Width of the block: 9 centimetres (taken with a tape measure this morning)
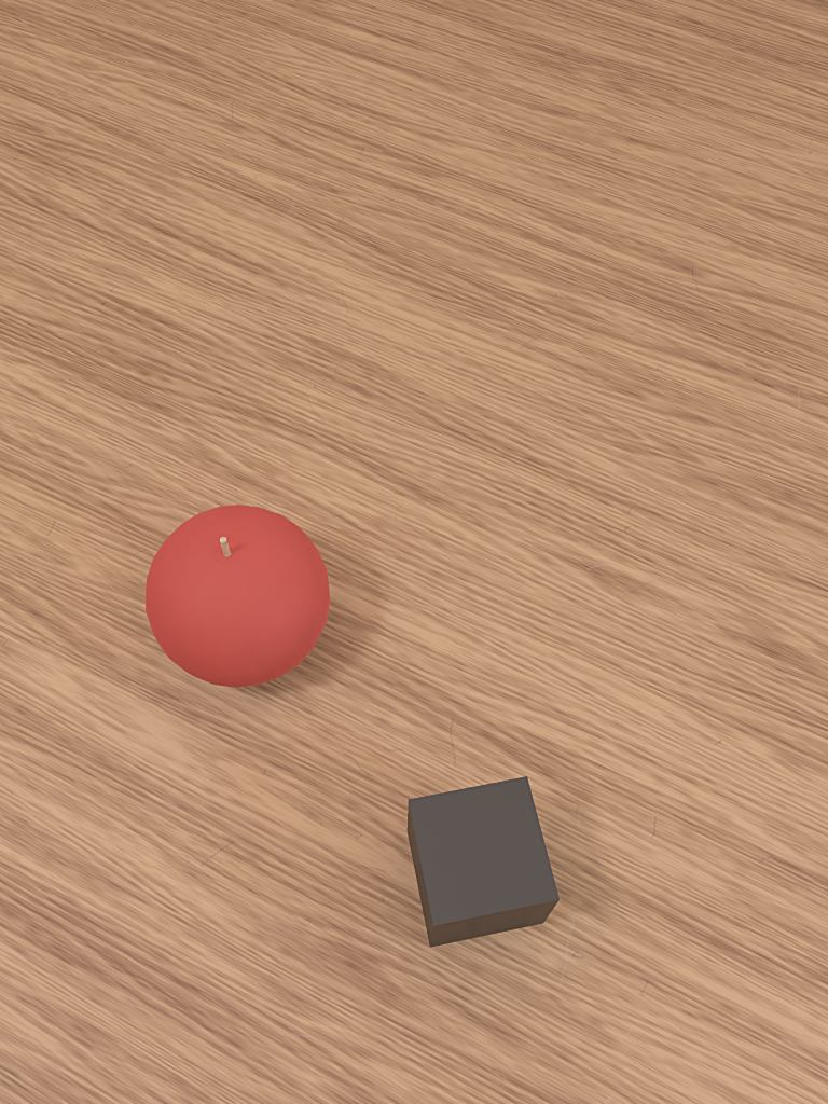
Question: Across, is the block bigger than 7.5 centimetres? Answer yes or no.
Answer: yes

